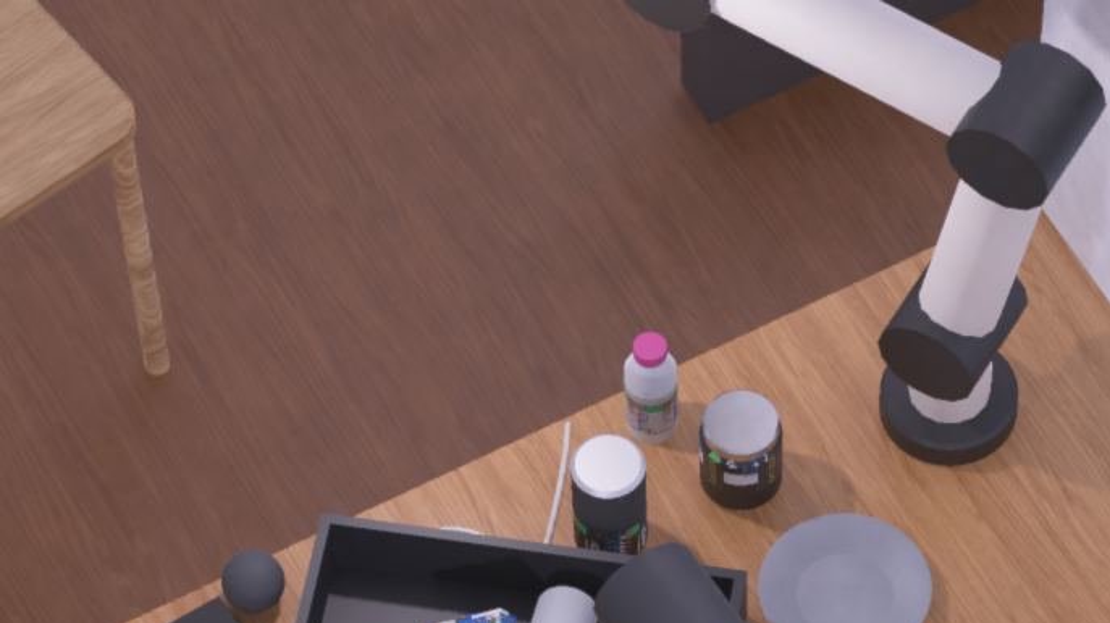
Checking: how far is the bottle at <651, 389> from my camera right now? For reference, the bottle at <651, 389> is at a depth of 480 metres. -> 480 metres can't be right. It looks like about 4.74 metres.
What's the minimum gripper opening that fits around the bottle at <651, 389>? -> 0.04 metres
